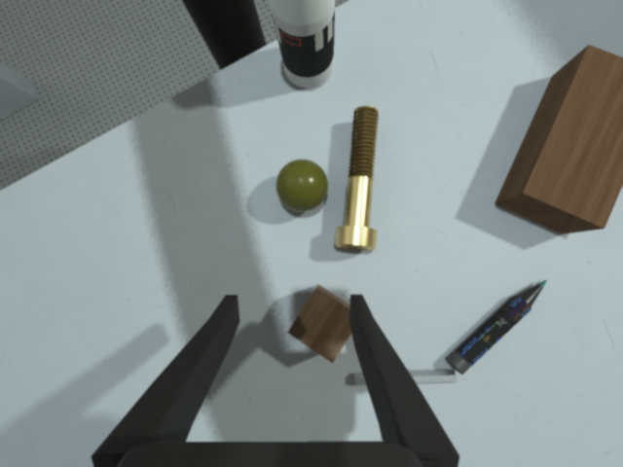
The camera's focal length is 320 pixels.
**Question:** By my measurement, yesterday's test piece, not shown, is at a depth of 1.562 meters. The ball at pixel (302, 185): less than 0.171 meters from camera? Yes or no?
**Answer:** no

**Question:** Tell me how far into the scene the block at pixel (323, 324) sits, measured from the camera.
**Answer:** 0.214 meters

